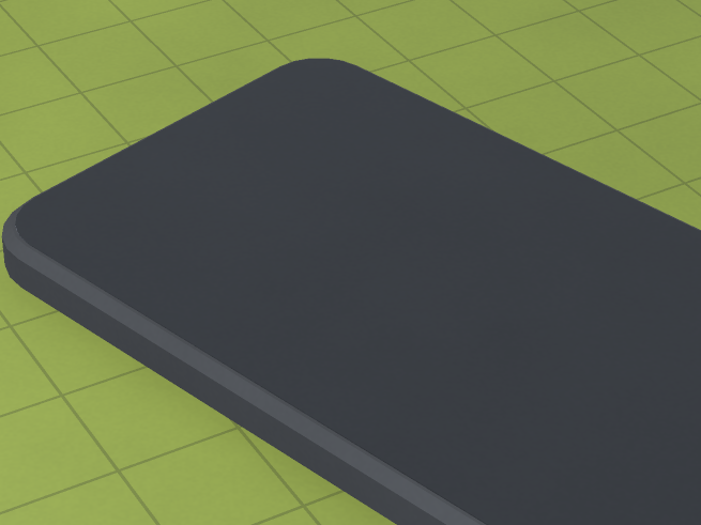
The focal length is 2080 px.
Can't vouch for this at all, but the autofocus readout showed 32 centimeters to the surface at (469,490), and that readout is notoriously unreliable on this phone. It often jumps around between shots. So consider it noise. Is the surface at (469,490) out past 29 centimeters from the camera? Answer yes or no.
no
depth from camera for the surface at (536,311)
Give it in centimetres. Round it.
28 centimeters
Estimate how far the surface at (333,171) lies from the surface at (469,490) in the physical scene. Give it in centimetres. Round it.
7 centimeters
